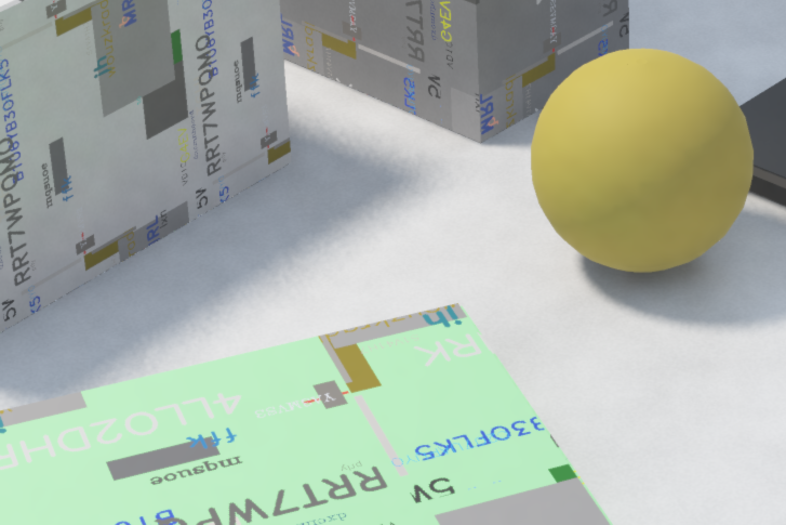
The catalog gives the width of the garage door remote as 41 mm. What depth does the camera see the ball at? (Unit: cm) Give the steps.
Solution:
Real size ≈ 5.3 cm
Opposite edges: (531, 160), (753, 160)
Size in pixels = 753 − 531 = 222 px
Focal length ≈ 2570 px
Depth = focal length × real size / size in pixels = 2570 × 5.3 / 222 = 61.4 cm
